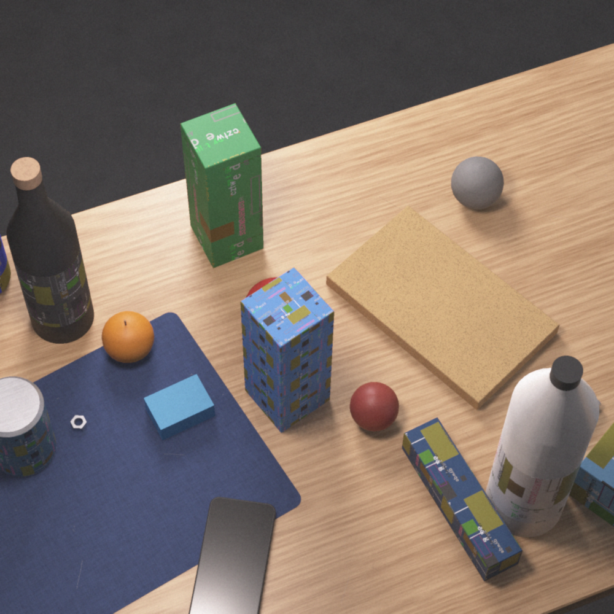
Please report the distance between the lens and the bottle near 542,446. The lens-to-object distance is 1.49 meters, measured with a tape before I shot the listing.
1.49 meters.
